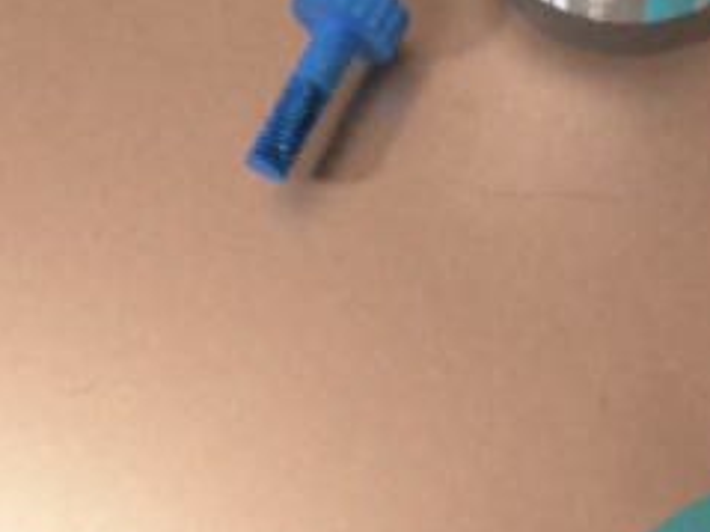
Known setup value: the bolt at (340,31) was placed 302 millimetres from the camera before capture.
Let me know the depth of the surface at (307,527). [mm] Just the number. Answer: 286
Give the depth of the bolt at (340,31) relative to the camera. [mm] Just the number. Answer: 302
